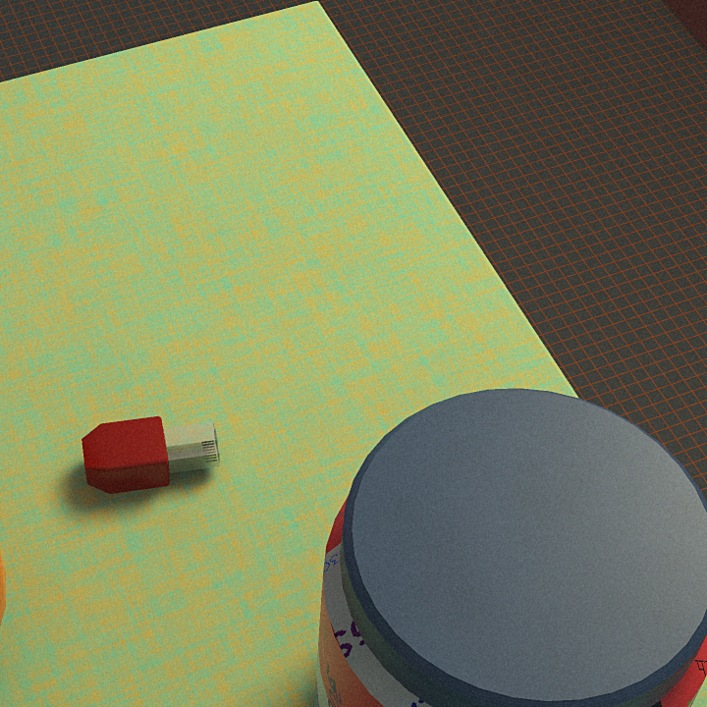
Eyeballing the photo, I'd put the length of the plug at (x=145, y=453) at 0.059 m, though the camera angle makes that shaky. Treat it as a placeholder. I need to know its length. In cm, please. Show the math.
Depth ≈ 44.9 cm
Opposite edges: (85, 461), (217, 443)
Span in the image = √((217 - 85)² + (461 - 443)²) = 133 px
Focal length ≈ 1560 px
Physical span = depth · span in the image / focal length = 44.9 · 133 / 1560 = 3.8 cm
